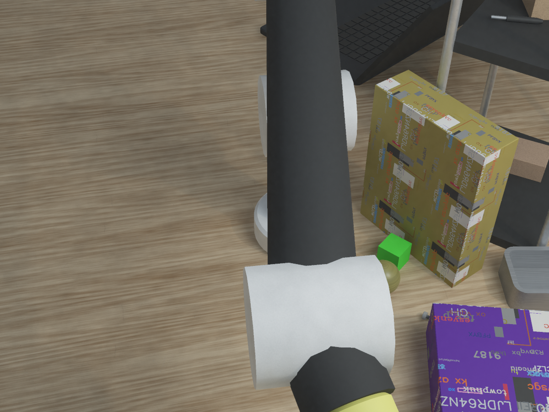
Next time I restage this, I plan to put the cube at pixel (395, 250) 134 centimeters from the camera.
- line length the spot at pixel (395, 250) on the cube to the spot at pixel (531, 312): 18 centimeters
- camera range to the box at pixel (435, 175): 88 centimeters
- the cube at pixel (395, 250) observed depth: 95 centimeters
